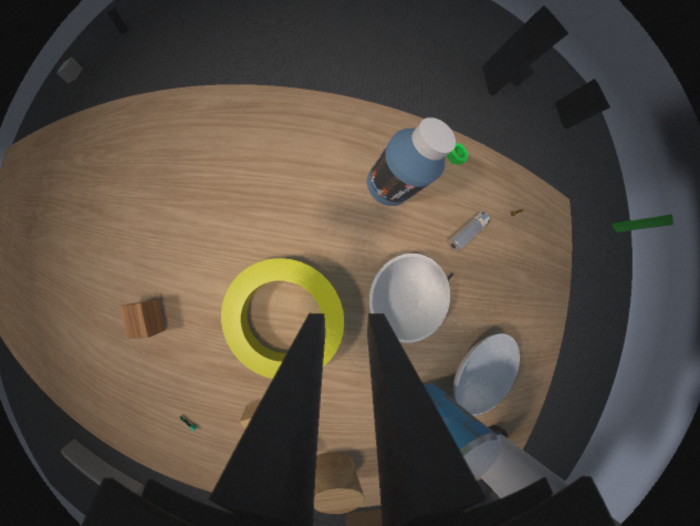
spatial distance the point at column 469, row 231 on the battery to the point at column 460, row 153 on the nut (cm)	11
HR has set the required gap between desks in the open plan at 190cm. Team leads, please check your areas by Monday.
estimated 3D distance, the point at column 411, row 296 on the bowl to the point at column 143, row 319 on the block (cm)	28
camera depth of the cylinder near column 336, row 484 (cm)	17
